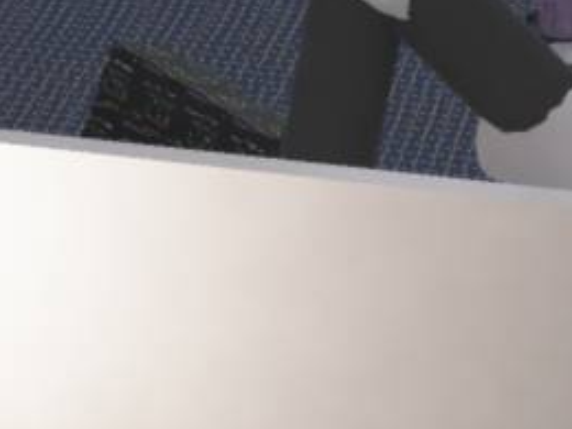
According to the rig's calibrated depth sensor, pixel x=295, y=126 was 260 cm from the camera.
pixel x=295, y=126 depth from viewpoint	260 cm.
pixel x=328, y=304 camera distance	224 cm.
